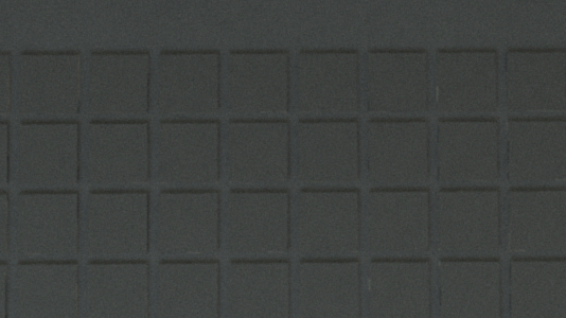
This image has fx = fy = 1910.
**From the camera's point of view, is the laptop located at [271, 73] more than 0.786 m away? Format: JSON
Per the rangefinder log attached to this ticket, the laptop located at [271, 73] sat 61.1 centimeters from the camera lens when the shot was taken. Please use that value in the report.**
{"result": false}

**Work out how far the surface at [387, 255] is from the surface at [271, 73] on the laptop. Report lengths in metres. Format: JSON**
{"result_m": 0.069}

